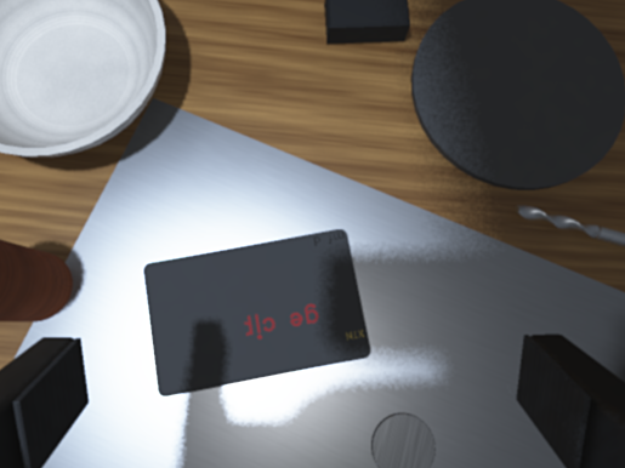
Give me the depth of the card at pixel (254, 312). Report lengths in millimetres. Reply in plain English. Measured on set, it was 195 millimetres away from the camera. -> That's 195 millimetres.
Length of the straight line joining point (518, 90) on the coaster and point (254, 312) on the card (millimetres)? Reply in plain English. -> I get 152 millimetres.
